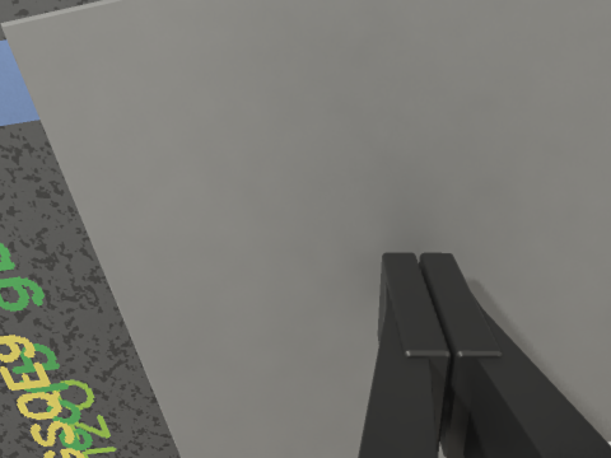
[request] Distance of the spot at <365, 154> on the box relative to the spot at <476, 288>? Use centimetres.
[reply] 4.1
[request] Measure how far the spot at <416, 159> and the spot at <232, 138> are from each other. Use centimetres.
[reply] 3.9
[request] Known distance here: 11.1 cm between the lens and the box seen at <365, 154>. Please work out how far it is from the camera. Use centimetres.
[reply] 11.1
